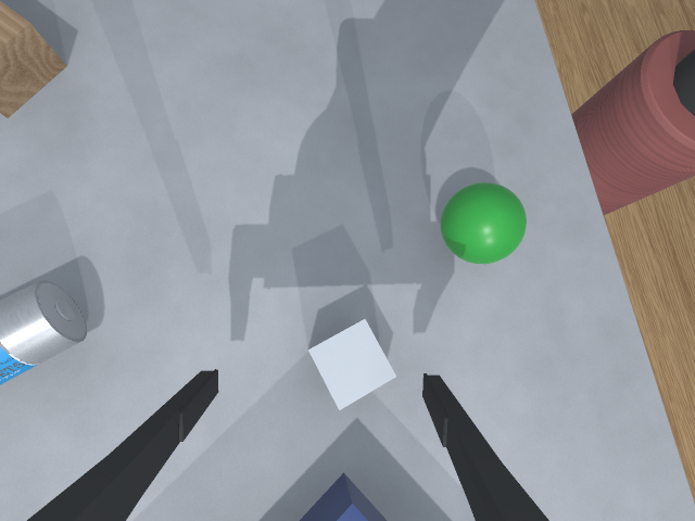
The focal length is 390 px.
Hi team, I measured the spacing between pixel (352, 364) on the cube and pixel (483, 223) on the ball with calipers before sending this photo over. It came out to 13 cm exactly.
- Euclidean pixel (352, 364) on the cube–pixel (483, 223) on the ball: 13 cm
